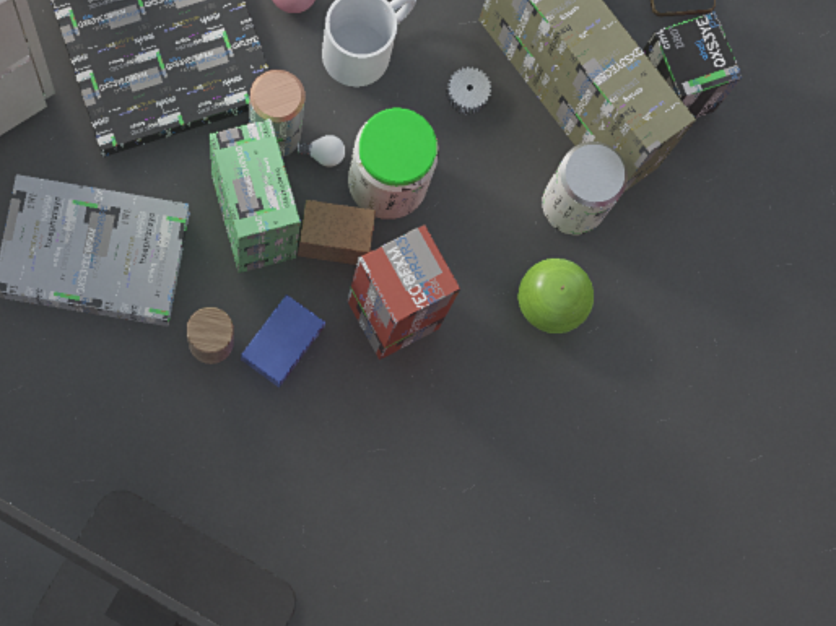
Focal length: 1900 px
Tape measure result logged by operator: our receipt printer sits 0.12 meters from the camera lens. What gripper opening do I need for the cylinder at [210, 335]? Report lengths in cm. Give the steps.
Distance ≈ 184.4 cm
Opposite edges: (187, 335), (233, 335)
Size in pixels = 233 - 187 = 46 px
Real size = distance * size in pixels / focal length = 184.4 * 46 / 1900 = 4.5 cm
